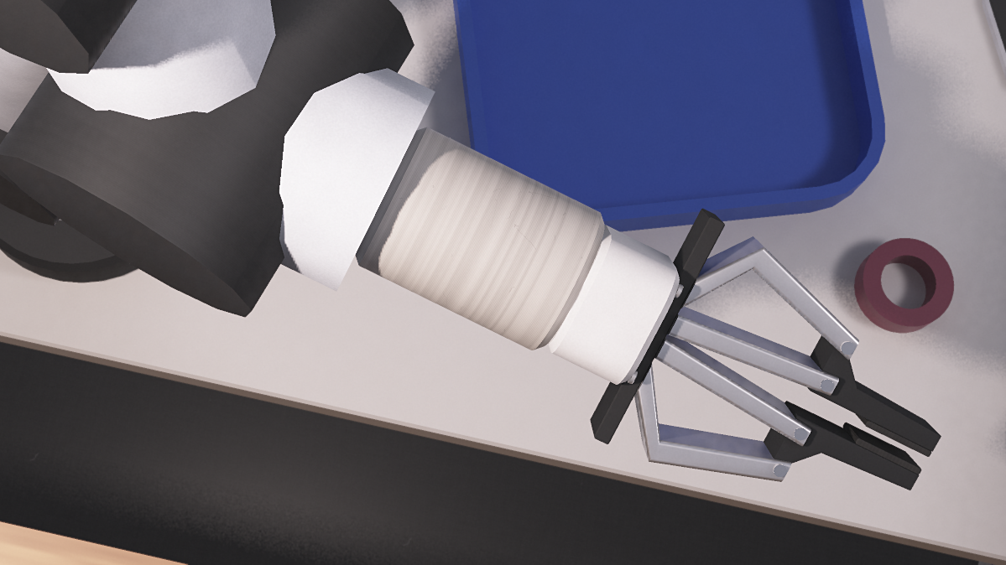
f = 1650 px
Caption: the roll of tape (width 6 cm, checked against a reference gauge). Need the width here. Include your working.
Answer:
Actual size = 6.0 cm (from the question)
No estimate is needed, so the answer is 6.0 cm.
